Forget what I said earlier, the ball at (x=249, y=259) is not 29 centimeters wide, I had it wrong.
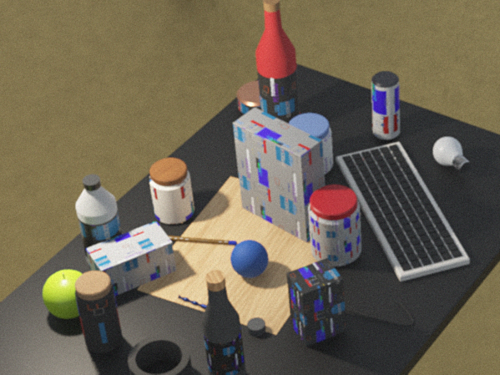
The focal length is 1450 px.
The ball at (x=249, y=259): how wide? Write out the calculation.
Depth ≈ 250.9 cm
Endpoints: (230, 258), (268, 258)
Size in the image = 268 − 230 = 38 px
Real size = depth × size in the image / focal length = 250.9 × 38 / 1450 = 6.6 cm
